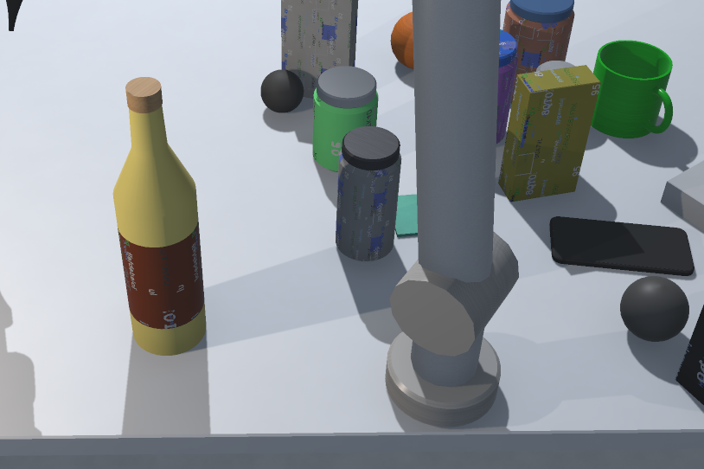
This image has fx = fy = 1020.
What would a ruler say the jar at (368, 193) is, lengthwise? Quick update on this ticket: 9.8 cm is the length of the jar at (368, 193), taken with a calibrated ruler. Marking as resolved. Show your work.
Actual span = 9.8 cm (as stated)
So the length is 9.8 cm.
